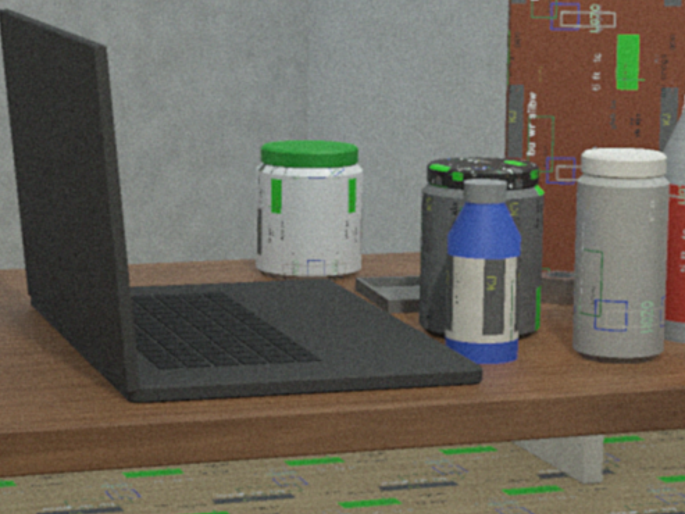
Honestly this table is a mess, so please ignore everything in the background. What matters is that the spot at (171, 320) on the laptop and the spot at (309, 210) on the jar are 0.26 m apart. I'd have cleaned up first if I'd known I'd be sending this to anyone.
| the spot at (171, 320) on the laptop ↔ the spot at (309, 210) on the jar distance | 0.26 m |
